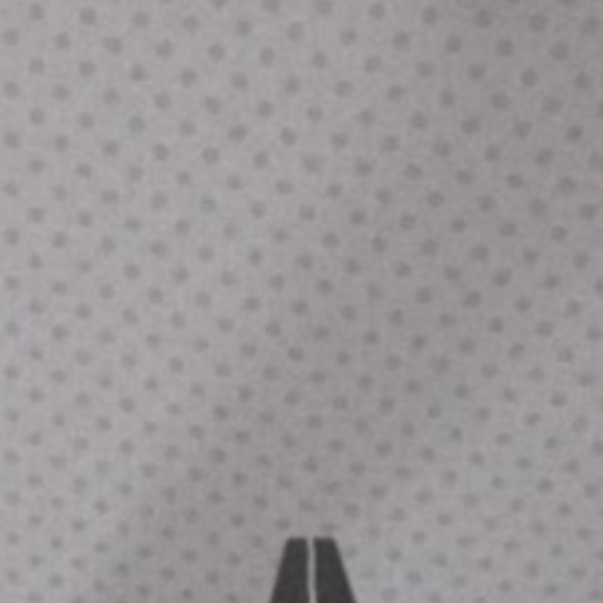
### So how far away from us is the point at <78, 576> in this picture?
Around 50.9 centimetres.

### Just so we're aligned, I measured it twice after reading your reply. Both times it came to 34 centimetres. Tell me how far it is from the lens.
34 centimetres.

